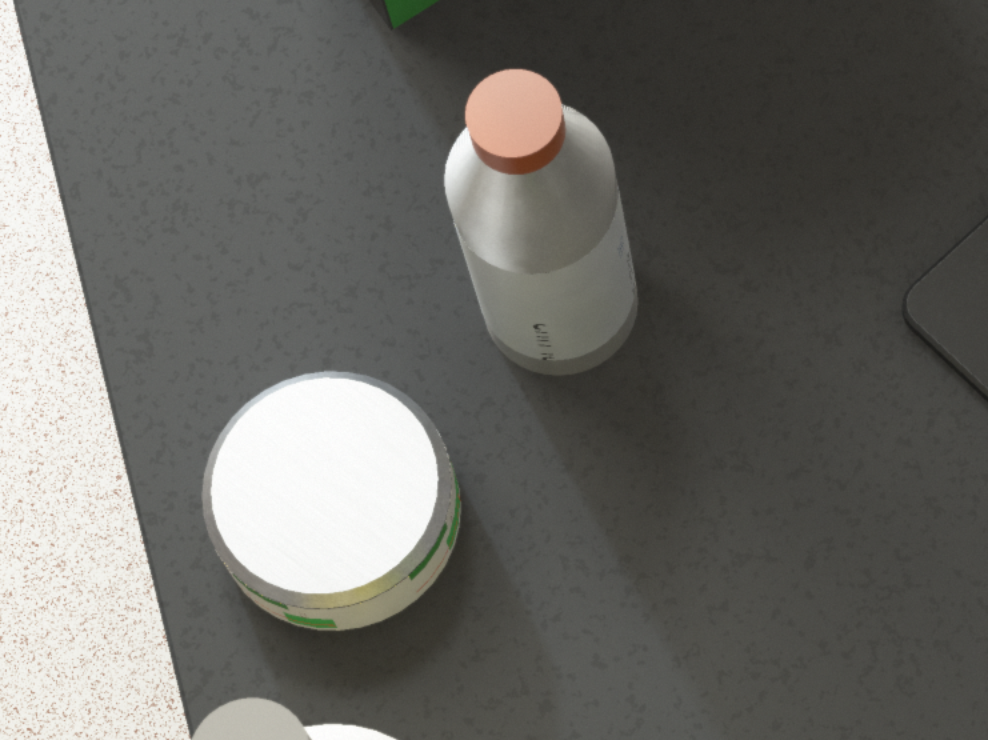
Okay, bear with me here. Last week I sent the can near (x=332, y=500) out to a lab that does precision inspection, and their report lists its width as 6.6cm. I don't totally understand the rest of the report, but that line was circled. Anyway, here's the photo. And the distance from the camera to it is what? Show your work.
True size ≈ 6.6 cm (from the question)
Endpoints: (221, 557), (444, 445)
Size in the image = √((444 - 221)² + (557 - 445)²) = 250 px
Focal length ≈ 3160 px
Depth = focal length × true size / size in the image = 3160 × 6.6 / 250 = 83.4 cm
